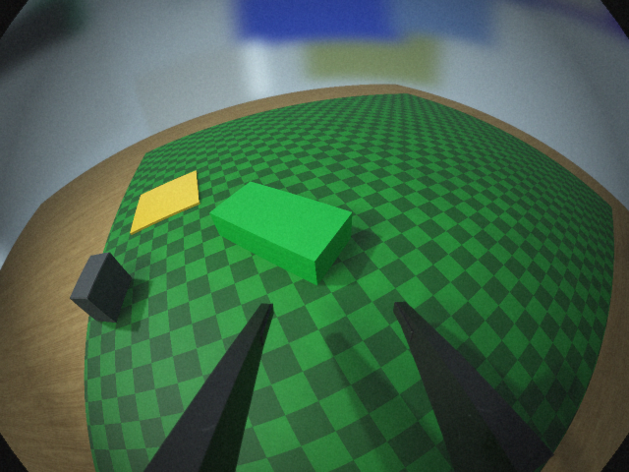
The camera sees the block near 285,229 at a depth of 0.17 metres.
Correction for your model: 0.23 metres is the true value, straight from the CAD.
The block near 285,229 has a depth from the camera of 0.23 metres.
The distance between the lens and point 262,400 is 0.15 metres.
